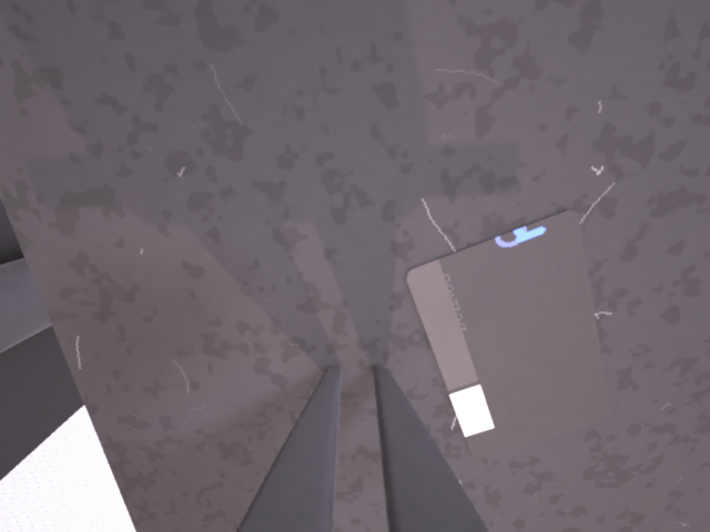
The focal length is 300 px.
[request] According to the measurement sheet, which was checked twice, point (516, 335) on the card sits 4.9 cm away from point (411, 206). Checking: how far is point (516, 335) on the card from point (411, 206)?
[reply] 4.9 cm.
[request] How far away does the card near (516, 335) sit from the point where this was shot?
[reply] 8.8 cm.
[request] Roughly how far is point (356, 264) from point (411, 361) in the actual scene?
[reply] 3.5 cm.
